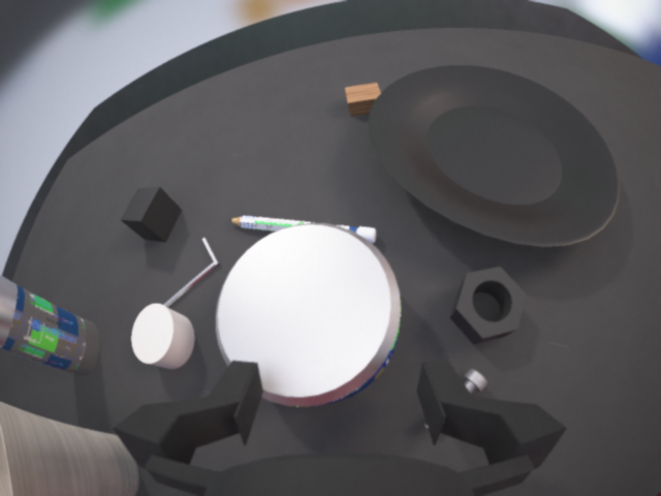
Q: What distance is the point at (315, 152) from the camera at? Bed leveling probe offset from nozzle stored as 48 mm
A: 211 mm.
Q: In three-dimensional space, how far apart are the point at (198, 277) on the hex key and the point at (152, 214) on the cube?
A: 66 mm.
